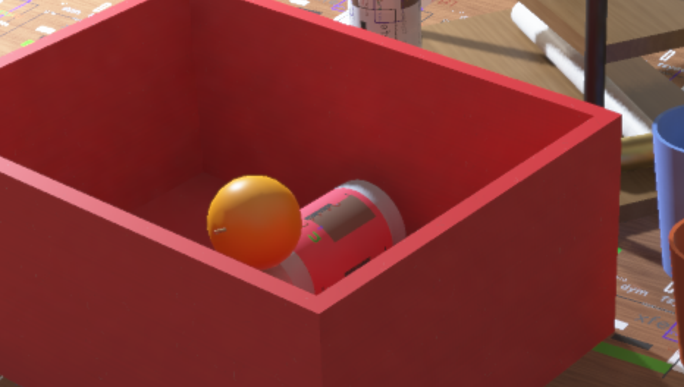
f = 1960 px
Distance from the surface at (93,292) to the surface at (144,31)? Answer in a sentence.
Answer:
Between the surface at (144,31) and the surface at (93,292), the distance is 31 cm.
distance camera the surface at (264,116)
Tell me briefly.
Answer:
The surface at (264,116) is at a depth of 149.8 cm.
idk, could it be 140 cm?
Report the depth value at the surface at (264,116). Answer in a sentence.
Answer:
The camera sees the surface at (264,116) at a depth of 149.8 cm.
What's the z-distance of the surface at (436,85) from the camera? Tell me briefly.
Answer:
The depth at the surface at (436,85) is 136.2 cm.
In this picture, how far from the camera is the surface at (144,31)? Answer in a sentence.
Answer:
The camera sees the surface at (144,31) at a depth of 147.5 cm.
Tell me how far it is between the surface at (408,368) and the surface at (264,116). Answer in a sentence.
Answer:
Measured point to point, the surface at (408,368) and the surface at (264,116) are 37.8 cm apart.
